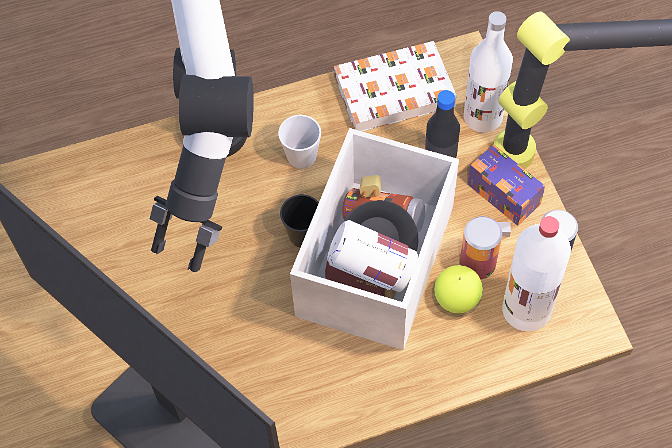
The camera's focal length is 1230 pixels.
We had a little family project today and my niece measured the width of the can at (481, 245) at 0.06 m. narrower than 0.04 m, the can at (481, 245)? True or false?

false

